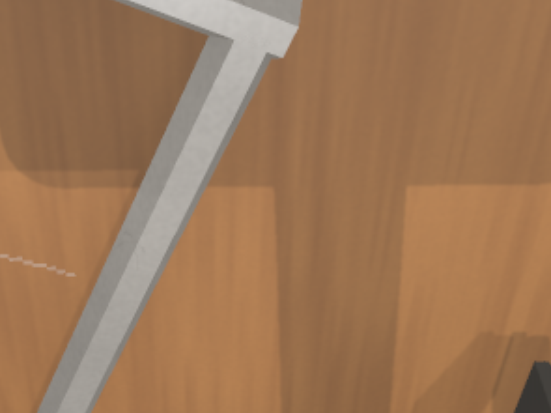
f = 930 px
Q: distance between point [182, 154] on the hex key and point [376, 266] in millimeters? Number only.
31

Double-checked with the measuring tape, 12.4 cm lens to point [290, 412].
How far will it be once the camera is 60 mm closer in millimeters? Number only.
64

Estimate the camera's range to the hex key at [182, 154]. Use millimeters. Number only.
92

